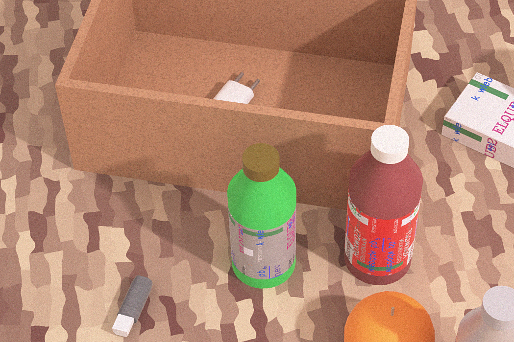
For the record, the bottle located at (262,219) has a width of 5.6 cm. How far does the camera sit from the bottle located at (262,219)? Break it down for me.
Physical size ≈ 5.6 cm, as given
Opposite edges: (229, 216), (295, 216)
Size in pixels = 295 - 229 = 66 px
Focal length ≈ 1160 px
Distance from the camera = focal length × physical size / size in pixels = 1160 × 5.6 / 66 = 98.4 cm
